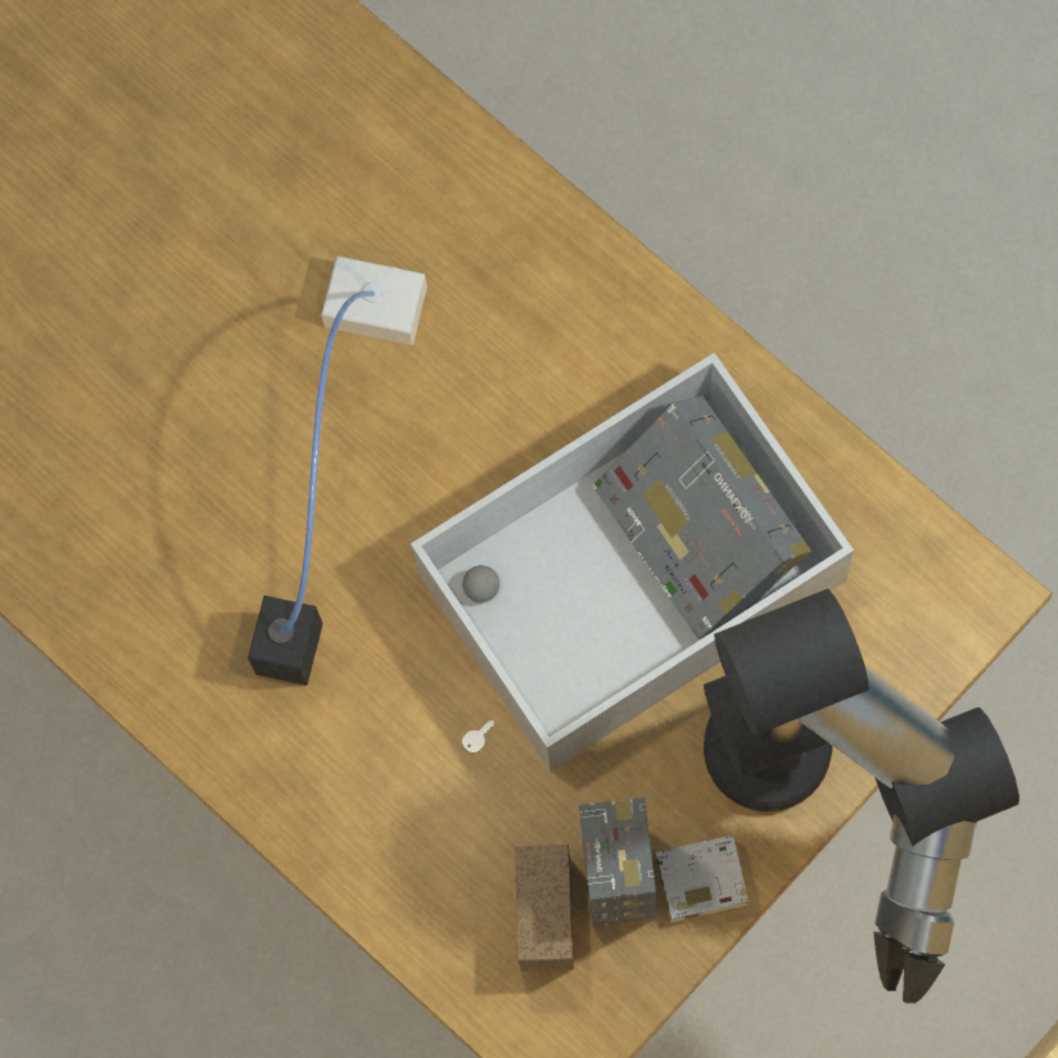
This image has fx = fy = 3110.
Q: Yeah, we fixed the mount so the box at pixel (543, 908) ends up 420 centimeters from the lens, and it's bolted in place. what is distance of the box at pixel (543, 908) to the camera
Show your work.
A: Depth ~ 420.0 cm (your figure)
Answer: 420.0 cm
